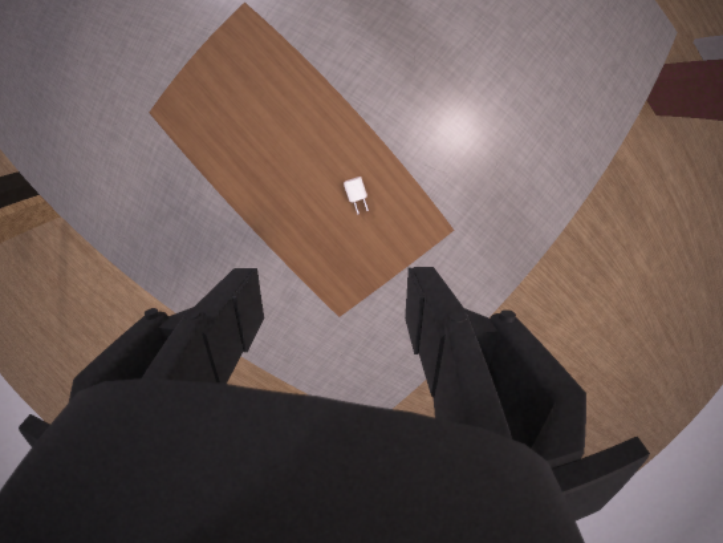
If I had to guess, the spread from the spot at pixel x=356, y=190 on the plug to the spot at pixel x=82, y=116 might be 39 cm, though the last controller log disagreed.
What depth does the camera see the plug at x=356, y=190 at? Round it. 38 cm
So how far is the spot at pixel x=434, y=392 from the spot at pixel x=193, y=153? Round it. 44 cm
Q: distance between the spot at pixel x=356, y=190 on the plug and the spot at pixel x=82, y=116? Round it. 51 cm
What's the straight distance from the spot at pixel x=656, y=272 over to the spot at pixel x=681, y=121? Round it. 82 cm
